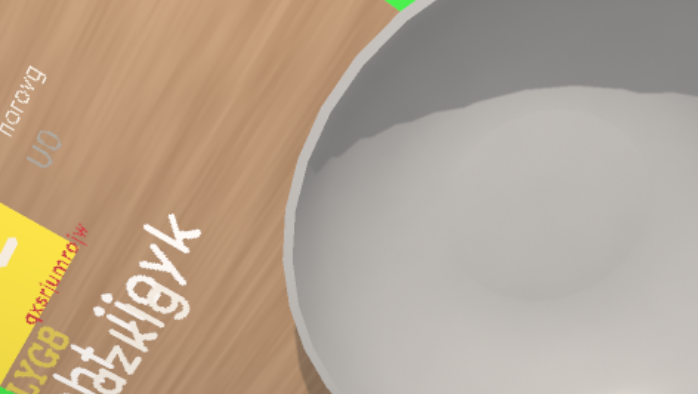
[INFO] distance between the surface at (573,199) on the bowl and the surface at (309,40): 11.3 centimeters.
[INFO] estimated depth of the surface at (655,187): 19.9 centimeters.
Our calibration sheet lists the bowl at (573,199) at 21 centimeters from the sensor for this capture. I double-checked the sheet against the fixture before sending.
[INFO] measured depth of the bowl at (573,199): 21 centimeters.
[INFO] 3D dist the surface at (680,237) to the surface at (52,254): 25.5 centimeters.
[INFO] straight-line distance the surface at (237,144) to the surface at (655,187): 16.3 centimeters.
